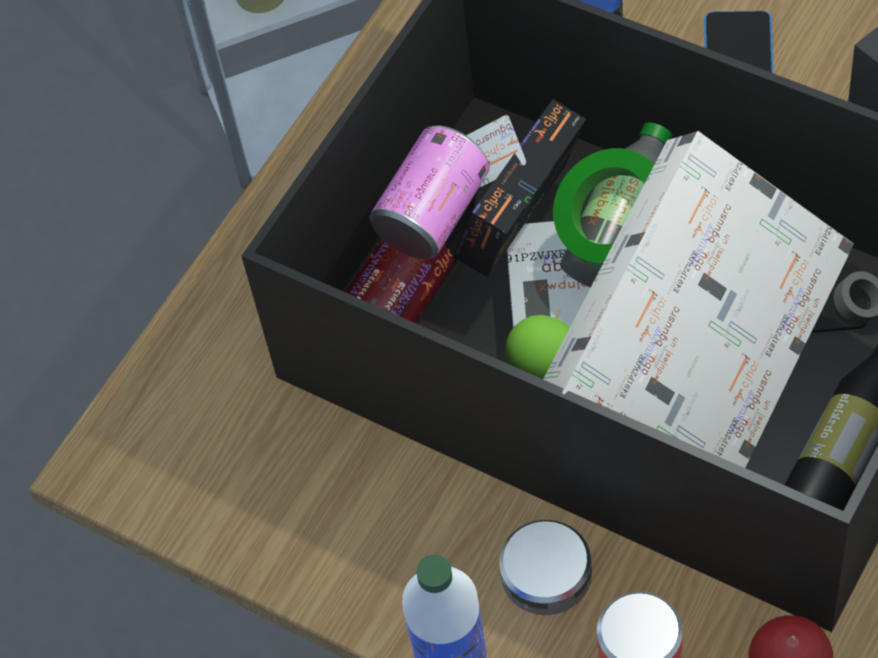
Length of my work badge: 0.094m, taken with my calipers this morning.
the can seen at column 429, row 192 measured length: 0.13m
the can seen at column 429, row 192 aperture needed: 0.07m
